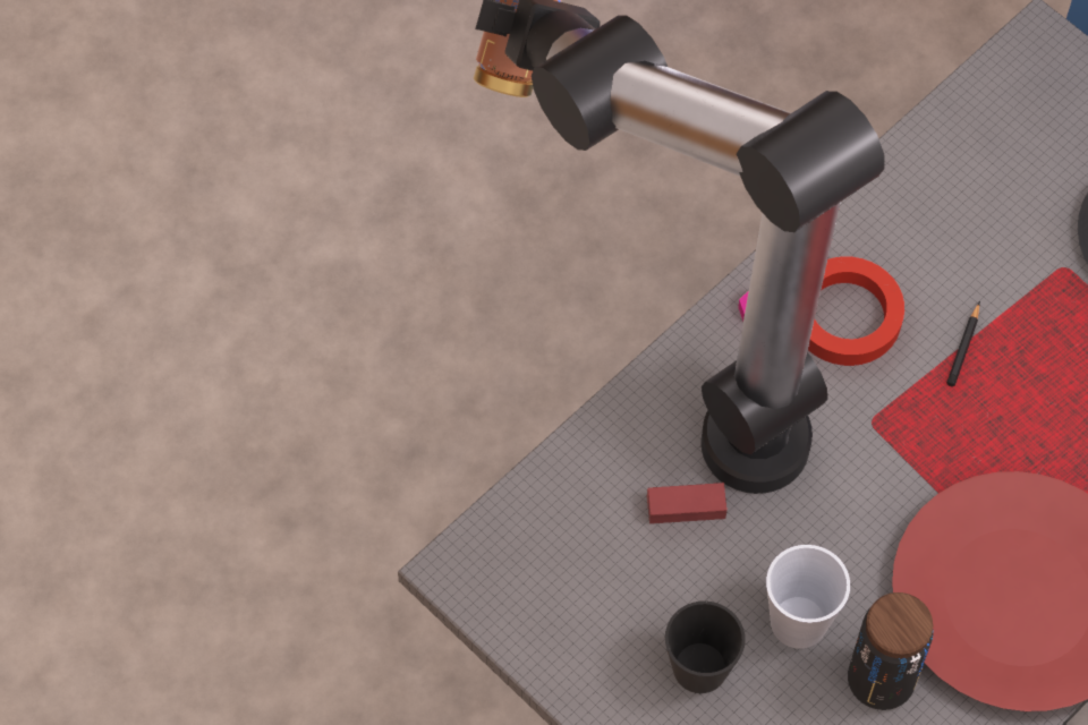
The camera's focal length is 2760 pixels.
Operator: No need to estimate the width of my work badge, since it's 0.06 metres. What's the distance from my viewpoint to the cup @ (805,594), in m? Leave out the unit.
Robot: 2.62
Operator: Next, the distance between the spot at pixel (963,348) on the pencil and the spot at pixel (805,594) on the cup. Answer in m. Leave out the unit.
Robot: 0.31
